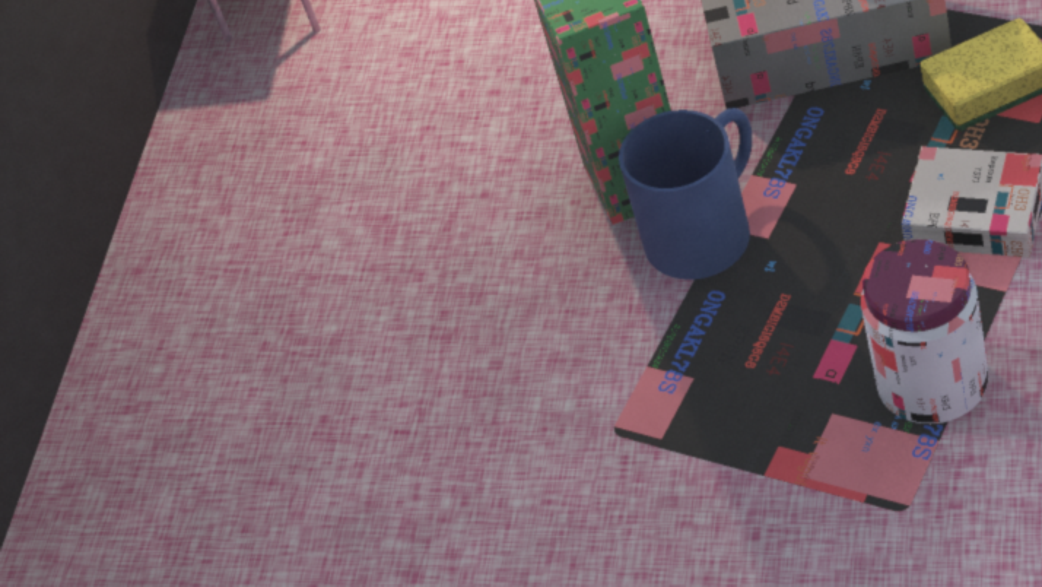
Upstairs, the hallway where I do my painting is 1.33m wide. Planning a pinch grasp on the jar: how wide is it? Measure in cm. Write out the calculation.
Distance: about 161.1 cm
Edge pixels: (869, 341), (980, 321)
Span in the image = sqrt((980 - 869)^2 + (341 - 321)^2) = 113 px
Focal length: about 2450 px
Real span = distance * span in the image / focal length = 161.1 * 113 / 2450 = 7.4 cm
